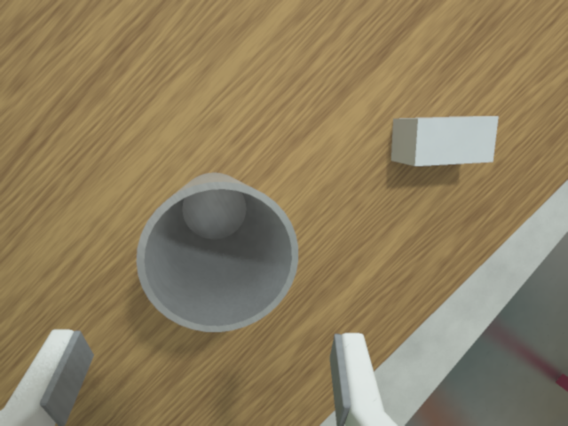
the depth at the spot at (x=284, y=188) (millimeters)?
256
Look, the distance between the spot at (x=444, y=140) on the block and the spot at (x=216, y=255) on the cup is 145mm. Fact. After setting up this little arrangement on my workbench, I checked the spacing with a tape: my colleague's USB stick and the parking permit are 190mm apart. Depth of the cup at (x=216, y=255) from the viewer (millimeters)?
208
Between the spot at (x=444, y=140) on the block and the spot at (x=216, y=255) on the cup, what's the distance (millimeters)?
145
